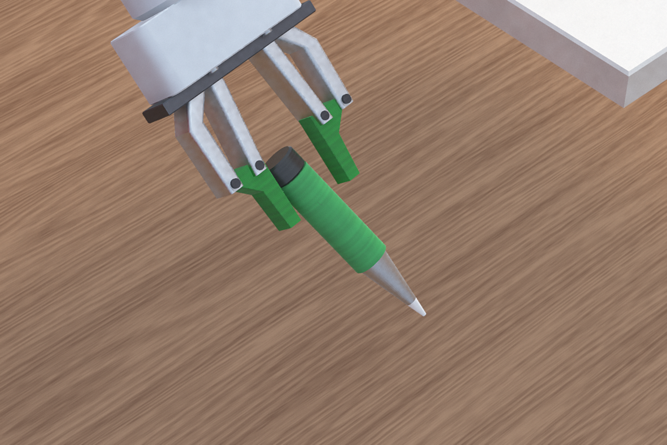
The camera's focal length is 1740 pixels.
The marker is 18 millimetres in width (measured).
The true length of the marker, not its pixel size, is 107 millimetres.
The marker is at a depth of 797 millimetres.
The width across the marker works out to 18 millimetres.
